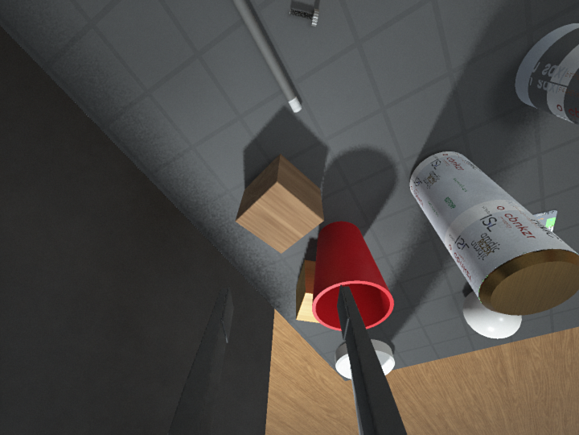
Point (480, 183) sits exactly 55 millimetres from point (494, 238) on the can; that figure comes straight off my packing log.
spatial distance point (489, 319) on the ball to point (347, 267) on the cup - 207 millimetres
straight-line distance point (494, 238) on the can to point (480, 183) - 55 millimetres
